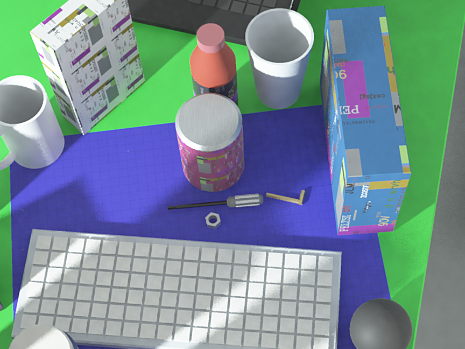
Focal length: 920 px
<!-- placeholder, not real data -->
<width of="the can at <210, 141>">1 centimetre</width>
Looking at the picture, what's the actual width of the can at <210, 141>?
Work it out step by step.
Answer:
Distance from the camera: about 102.1 cm
Edges: (179, 143), (243, 140)
Size in pixels = sqrt((243 - 179)^2 + (143 - 140)^2) = 64 px
True size = distance from the camera * size in pixels / focal length = 102.1 * 64 / 920 = 7.1 cm
